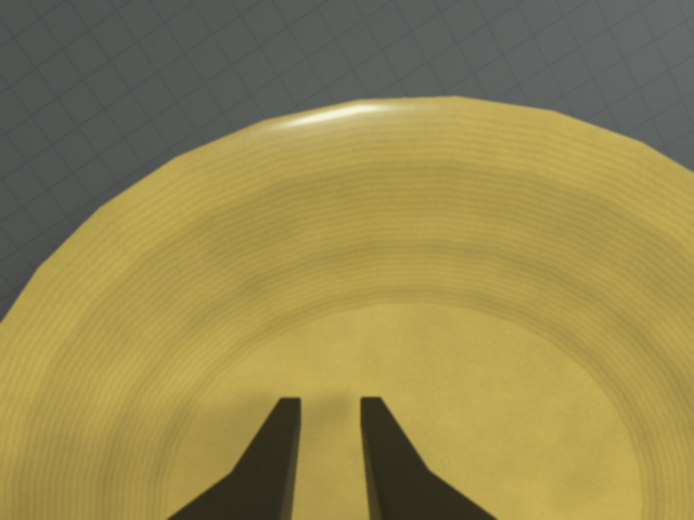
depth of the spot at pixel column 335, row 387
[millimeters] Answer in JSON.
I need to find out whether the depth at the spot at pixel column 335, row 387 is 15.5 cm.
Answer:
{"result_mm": 149}
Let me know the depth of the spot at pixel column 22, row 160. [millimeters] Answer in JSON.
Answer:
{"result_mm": 138}
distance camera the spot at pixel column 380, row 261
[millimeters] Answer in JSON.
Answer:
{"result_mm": 136}
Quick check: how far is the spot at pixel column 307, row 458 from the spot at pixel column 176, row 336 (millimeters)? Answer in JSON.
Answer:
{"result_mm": 54}
